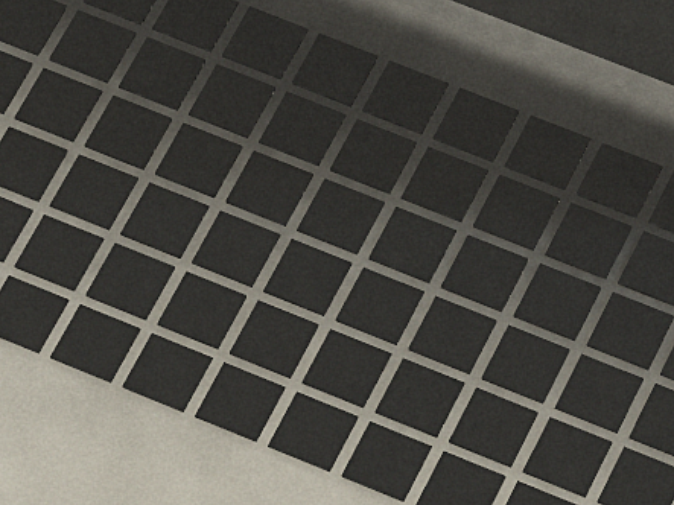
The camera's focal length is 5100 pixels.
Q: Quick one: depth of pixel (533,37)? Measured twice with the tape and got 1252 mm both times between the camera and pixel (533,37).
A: 1252 mm
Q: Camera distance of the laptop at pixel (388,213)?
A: 1232 mm
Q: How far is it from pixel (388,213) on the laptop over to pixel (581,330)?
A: 56 mm
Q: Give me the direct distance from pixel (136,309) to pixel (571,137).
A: 116 mm
